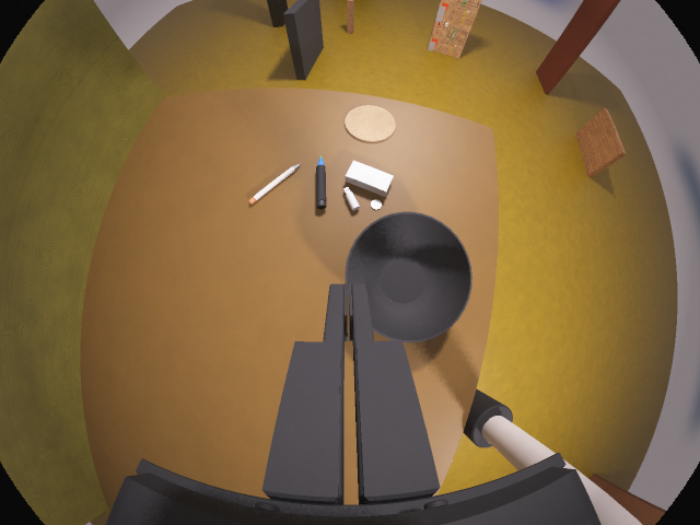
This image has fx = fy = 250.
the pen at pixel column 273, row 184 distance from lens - 41 cm
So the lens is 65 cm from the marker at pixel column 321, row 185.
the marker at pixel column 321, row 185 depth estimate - 65 cm
